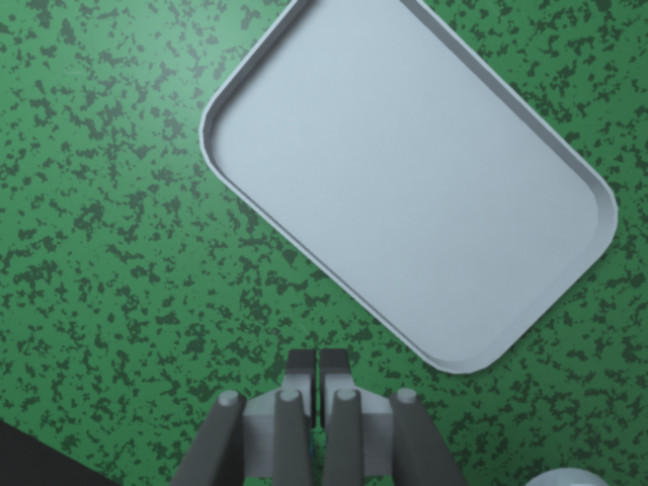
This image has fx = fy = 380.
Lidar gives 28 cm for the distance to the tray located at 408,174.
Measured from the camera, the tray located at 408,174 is 28 cm away.
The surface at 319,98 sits 27.4 cm from the camera.
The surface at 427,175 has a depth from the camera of 28 cm.
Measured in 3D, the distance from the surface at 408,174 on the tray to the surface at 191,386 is 23.6 cm.
